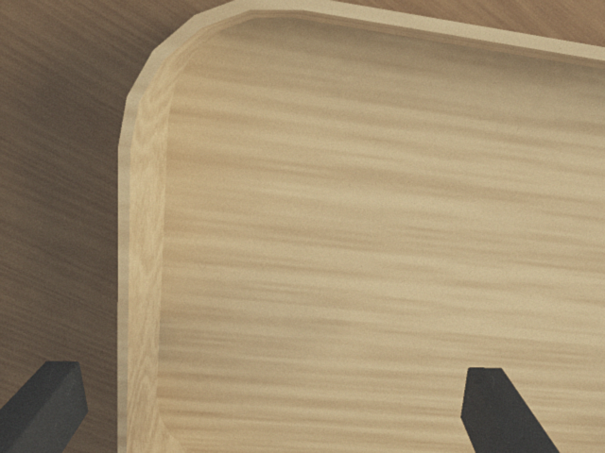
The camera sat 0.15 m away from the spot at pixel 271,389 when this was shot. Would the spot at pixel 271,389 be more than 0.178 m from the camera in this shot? No
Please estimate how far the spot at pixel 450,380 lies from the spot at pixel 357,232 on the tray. 0.064 m
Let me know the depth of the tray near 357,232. 0.131 m
